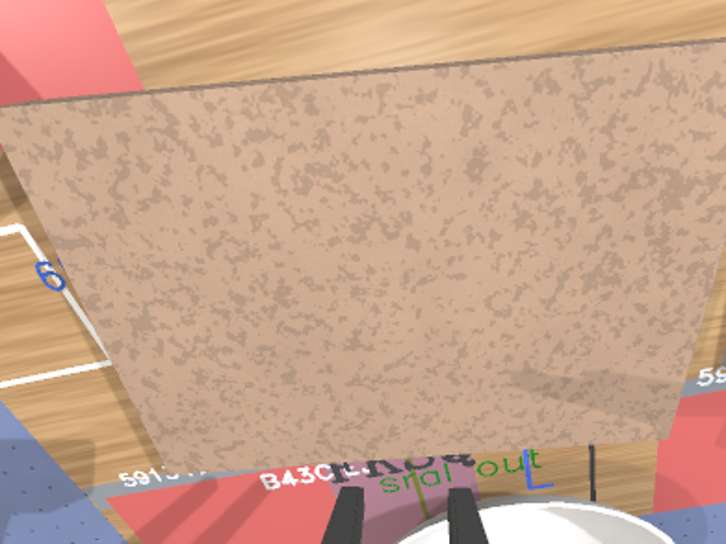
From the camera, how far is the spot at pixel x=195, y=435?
185 millimetres from the camera.

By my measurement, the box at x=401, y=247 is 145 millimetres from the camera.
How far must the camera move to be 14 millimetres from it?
That would be 131 millimetres.

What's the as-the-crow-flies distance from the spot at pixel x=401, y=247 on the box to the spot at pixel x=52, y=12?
I get 115 millimetres.

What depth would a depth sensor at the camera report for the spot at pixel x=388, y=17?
The depth is 138 millimetres.

